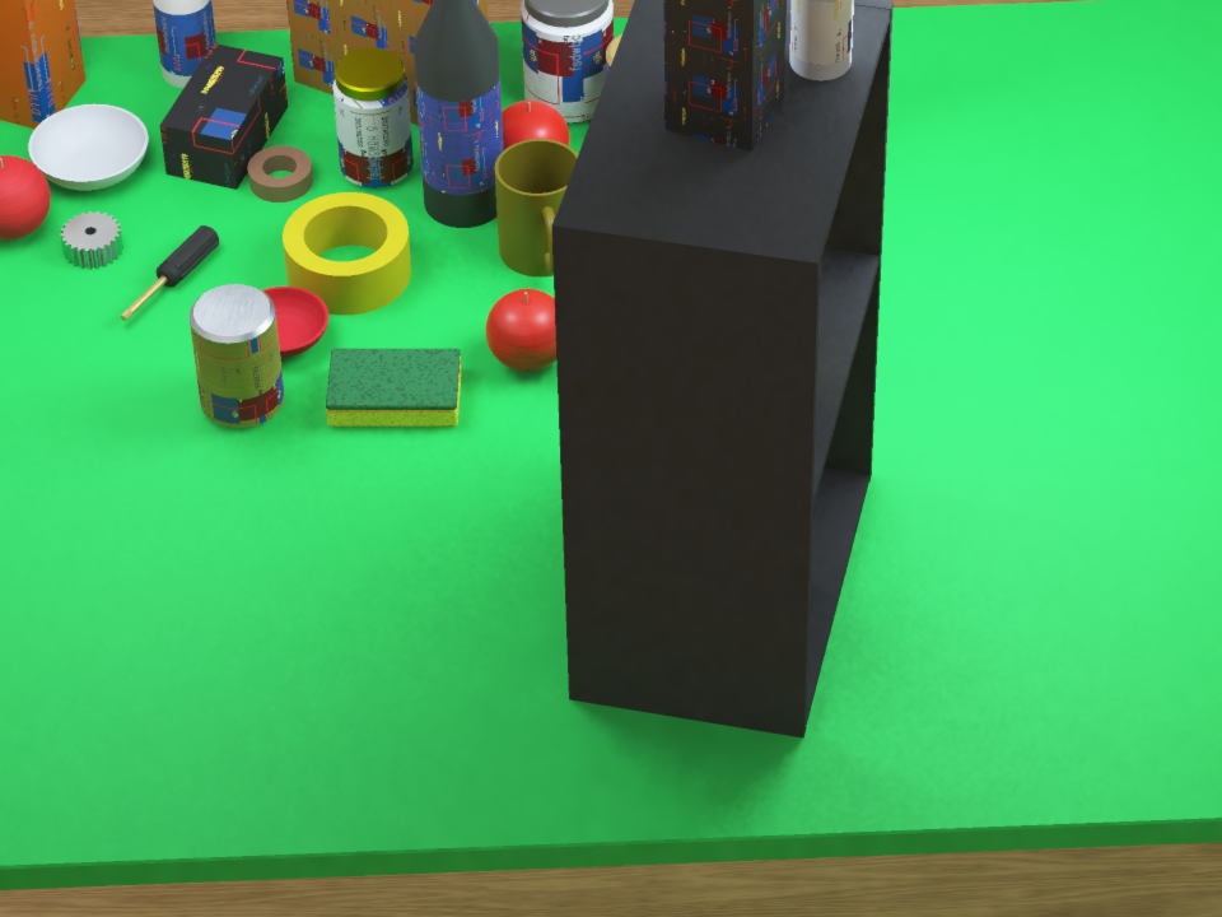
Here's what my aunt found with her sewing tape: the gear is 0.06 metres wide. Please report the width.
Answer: It's 0.06 metres, as stated.
